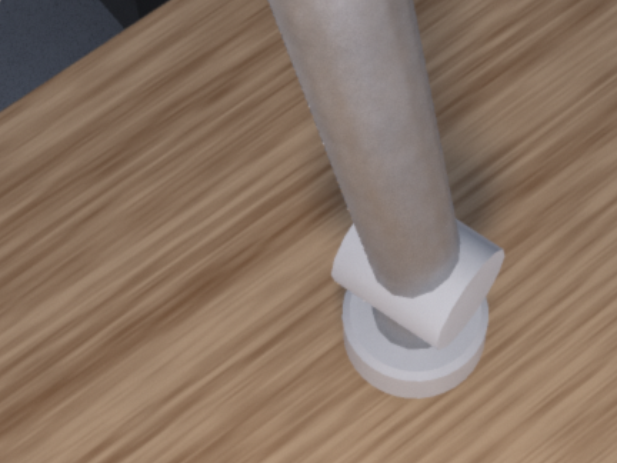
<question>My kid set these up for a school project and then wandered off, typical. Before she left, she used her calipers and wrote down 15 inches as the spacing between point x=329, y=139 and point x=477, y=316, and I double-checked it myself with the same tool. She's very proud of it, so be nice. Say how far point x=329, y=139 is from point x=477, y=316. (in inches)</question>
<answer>15</answer>
